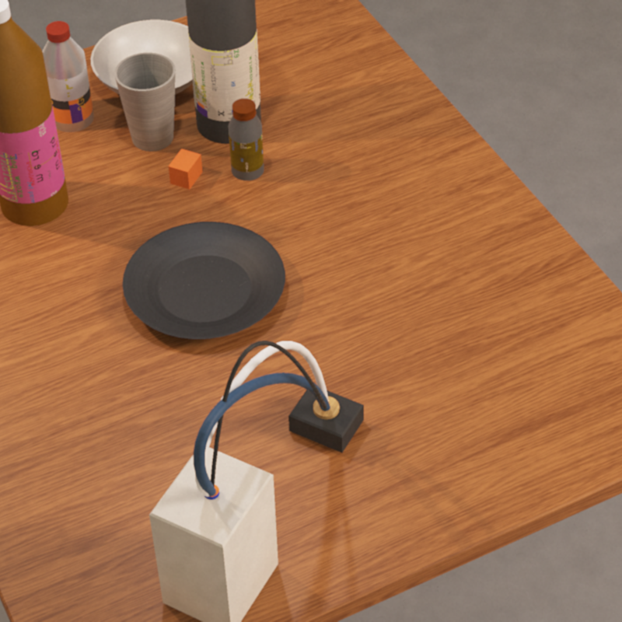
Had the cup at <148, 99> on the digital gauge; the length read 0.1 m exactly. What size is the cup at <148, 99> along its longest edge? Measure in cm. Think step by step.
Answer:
Real span = 10.0 cm (from the question)
No estimate is needed, so the answer is 10.0 cm.
